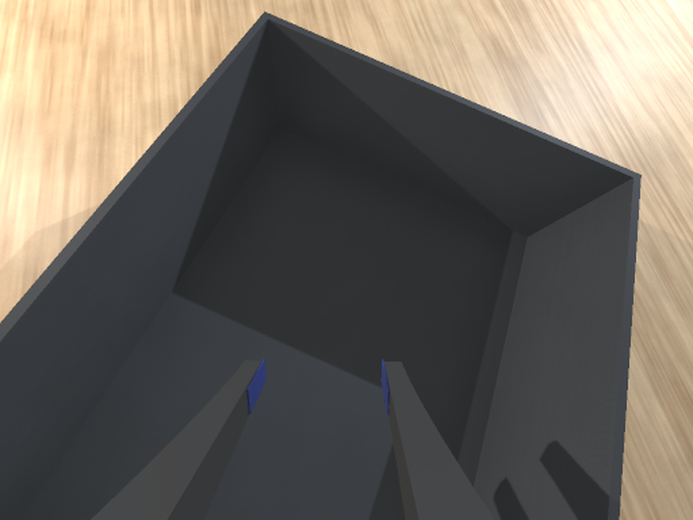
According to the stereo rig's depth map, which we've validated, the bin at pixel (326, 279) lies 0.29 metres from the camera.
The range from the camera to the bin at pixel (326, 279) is 0.29 metres.
